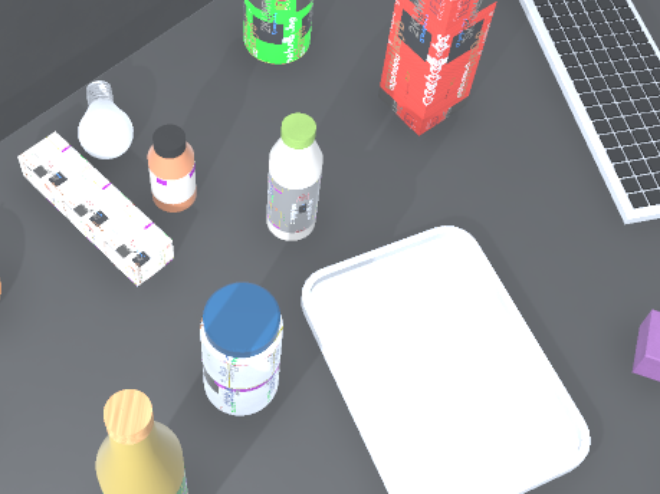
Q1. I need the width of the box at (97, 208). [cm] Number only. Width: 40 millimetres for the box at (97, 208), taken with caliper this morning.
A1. 4

